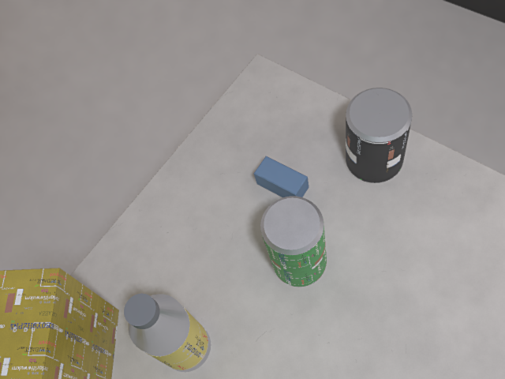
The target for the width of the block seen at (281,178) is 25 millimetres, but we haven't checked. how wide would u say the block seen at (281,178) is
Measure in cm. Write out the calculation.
Distance ≈ 71.7 cm
Edge pixels: (275, 192), (288, 166)
Size in the image = √((288 − 275)² + (192 − 166)²) = 29 px
Focal length ≈ 560 px
Real size = distance × size in the image / focal length = 71.7 × 29 / 560 = 3.7 cm
